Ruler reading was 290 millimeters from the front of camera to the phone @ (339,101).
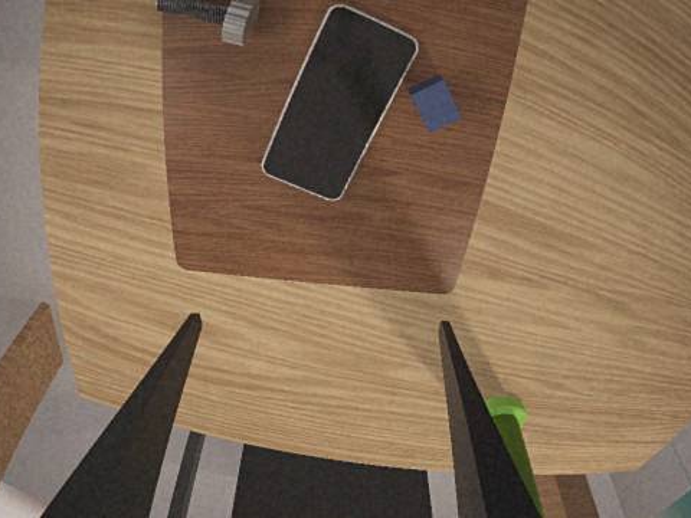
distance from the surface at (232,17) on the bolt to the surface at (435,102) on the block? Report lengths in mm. 147 millimeters
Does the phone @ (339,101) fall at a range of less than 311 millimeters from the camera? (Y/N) Y
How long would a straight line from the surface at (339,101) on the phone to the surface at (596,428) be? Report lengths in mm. 603 millimeters
